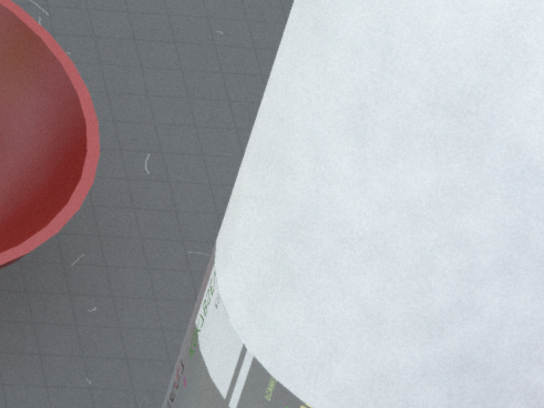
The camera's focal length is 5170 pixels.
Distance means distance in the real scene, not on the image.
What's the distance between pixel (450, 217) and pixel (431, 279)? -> 1.5 centimetres
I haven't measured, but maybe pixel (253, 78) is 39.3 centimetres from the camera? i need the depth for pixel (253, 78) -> 128.9 centimetres
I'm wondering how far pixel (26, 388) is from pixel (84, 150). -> 6.1 centimetres
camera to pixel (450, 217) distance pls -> 93.3 centimetres
